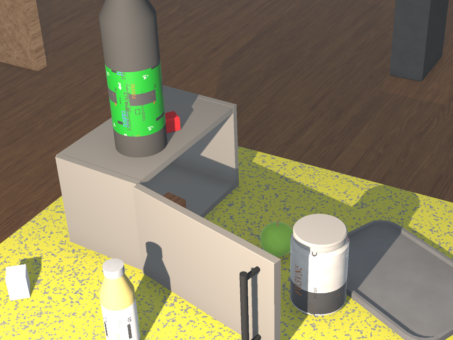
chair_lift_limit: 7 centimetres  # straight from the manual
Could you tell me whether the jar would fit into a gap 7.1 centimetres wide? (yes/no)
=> no
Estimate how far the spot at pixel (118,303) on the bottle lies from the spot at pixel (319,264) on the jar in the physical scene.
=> 29.7 centimetres
